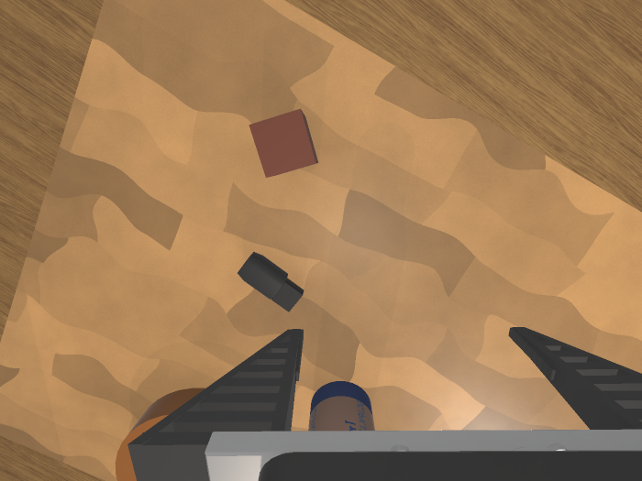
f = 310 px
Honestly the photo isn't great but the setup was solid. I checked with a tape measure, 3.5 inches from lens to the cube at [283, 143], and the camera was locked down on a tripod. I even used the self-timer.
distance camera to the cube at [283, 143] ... 3.5 inches
